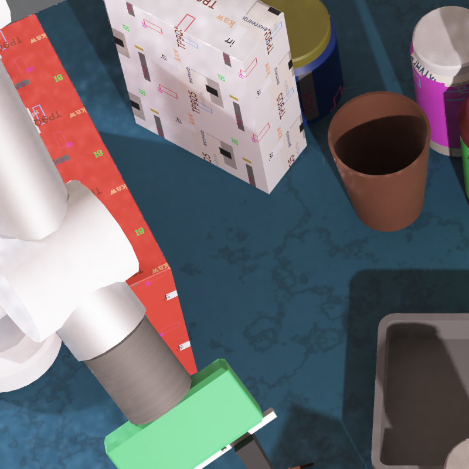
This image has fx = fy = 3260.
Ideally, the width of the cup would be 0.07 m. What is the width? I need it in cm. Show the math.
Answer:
Depth ≈ 287.7 cm
Edges: (332, 155), (427, 165)
Apparent size = √((427 - 332)² + (165 - 155)²) = 96 px
Real size = depth × apparent size / focal length = 287.7 × 96 / 3260 = 8.5 cm
